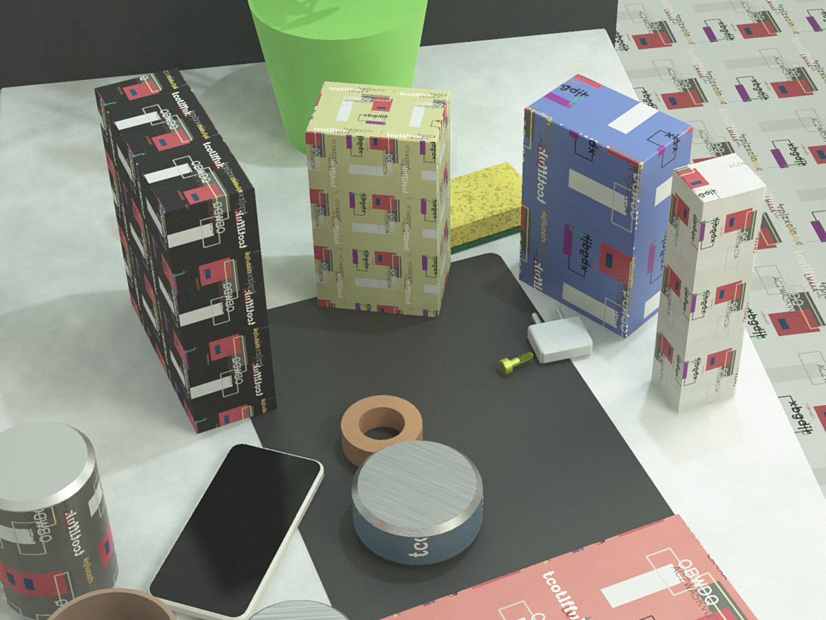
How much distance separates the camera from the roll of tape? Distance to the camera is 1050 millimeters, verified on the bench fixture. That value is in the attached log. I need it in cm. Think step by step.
Distance: about 105.0 cm (given)
There's nothing to calculate: the depth is 105.0 cm.
